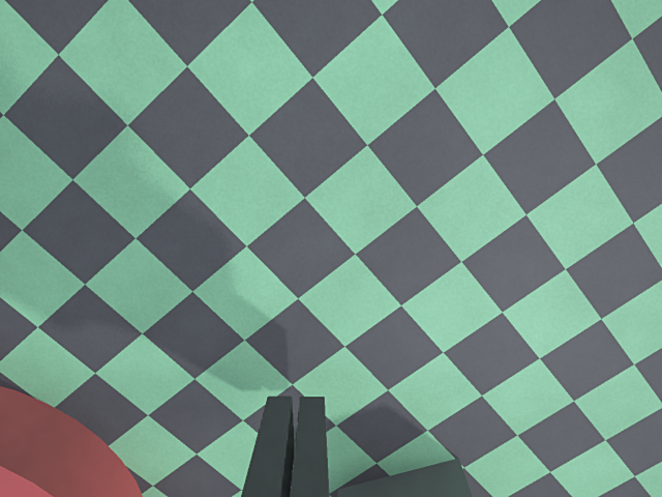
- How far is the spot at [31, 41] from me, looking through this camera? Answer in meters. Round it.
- 0.11 meters.
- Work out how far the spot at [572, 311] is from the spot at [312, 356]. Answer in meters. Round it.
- 0.08 meters.
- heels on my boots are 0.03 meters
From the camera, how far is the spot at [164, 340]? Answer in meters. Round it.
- 0.14 meters.
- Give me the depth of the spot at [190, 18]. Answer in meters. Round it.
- 0.11 meters.
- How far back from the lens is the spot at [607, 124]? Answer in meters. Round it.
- 0.12 meters.
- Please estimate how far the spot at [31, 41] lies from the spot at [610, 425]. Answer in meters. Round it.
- 0.2 meters.
